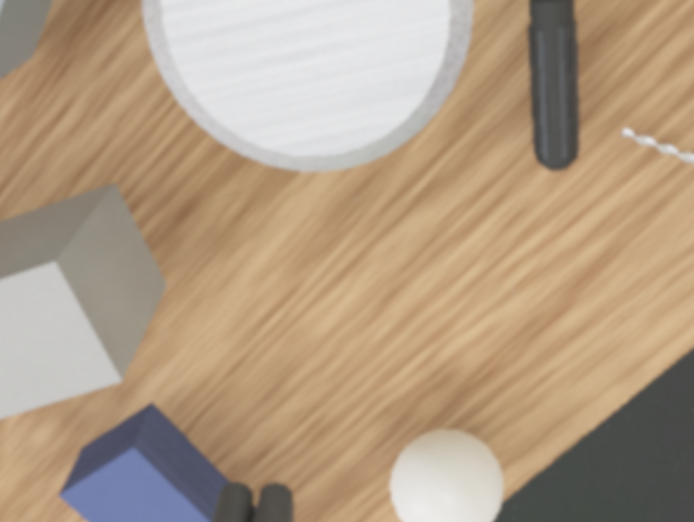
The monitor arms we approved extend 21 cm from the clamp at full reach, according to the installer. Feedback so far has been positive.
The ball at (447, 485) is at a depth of 31 cm.
